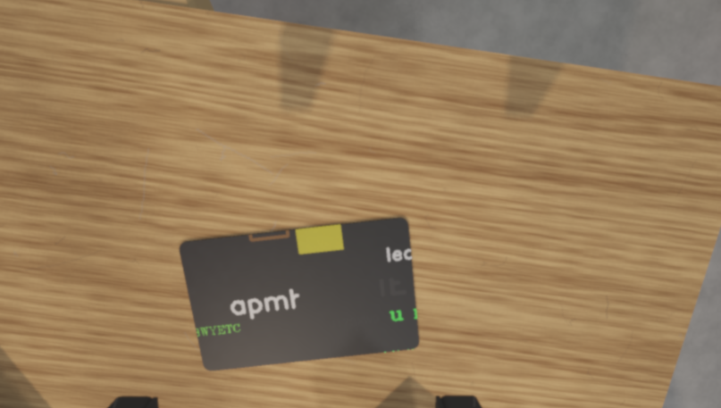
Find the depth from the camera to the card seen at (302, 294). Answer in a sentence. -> The distance between the lens and the card seen at (302, 294) is 0.165 m.
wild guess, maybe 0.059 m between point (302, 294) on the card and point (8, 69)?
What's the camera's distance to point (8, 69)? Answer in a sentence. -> The z-distance from the camera to point (8, 69) is 0.146 m.
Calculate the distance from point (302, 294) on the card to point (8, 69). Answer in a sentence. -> From point (302, 294) on the card to point (8, 69) it is 0.128 m.
